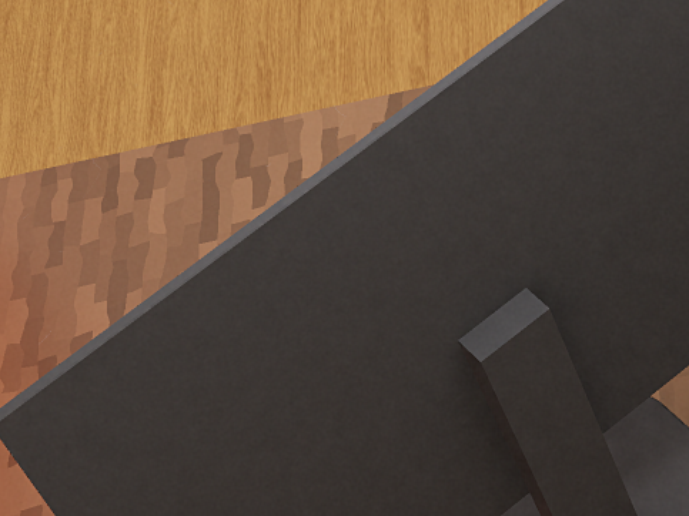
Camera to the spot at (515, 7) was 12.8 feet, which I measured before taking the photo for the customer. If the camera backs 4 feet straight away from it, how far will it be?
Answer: 16.8 feet
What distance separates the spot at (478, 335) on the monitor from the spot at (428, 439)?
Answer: 0.3 feet
